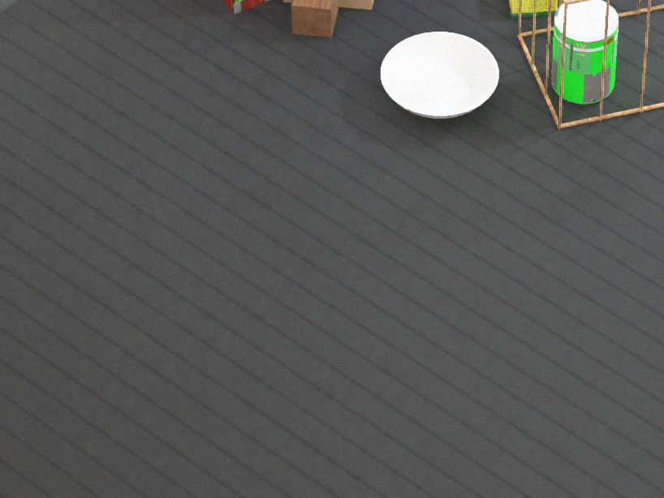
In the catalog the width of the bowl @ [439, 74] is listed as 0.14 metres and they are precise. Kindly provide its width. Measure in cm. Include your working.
Actual span ≈ 14.0 cm (given)
Answer: 14.0 cm
